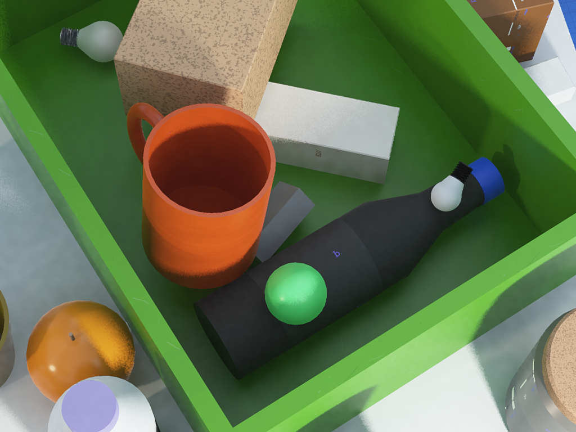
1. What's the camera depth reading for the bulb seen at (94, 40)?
34.2 inches
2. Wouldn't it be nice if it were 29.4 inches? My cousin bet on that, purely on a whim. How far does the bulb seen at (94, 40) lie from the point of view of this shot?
34.2 inches
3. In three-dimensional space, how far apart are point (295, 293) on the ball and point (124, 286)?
4.2 inches
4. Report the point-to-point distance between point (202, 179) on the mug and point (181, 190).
0.7 inches
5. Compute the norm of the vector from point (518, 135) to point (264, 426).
10.9 inches
